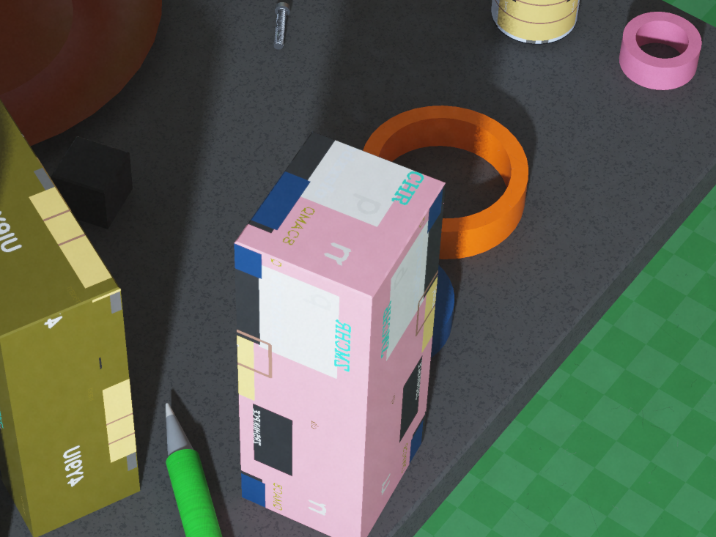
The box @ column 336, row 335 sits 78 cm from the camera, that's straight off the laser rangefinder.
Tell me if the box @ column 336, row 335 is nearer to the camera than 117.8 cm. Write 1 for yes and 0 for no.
1

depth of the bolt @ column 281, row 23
106.4 cm.

